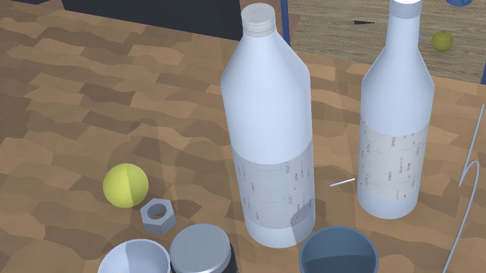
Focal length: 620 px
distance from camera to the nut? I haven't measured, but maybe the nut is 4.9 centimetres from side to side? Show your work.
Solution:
Real size ~ 3.9 cm
Opposite edges: (142, 220), (173, 212)
Apparent size = sqrt((173 - 142)**2 + (220 - 212)**2) = 32 px
Distance = focal length * real size / apparent size = 620 * 3.9 / 32 = 75.6 cm
